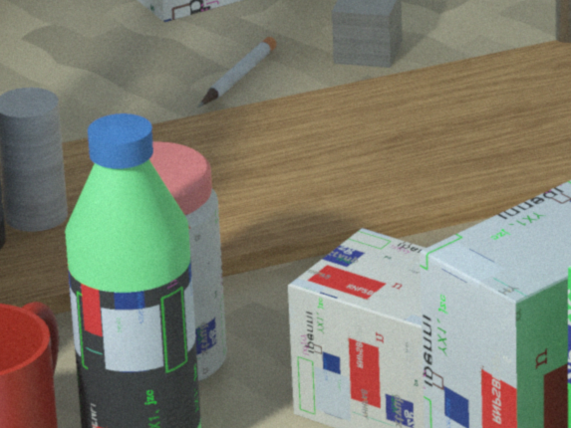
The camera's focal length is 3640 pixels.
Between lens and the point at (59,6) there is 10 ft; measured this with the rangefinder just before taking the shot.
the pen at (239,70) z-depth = 9.6 ft
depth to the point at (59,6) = 10 ft
